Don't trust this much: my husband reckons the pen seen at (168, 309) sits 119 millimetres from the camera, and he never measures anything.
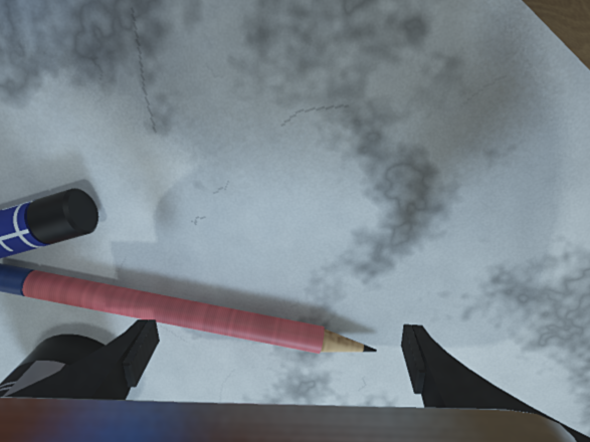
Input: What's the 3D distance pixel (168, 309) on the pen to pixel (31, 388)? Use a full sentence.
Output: A string stretched from pixel (168, 309) on the pen to pixel (31, 388) would measure 52 millimetres.
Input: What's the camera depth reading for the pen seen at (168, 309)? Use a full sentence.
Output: The range from the camera to the pen seen at (168, 309) is 143 millimetres.
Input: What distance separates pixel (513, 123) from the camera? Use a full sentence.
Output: The distance between the lens and pixel (513, 123) is 118 millimetres.
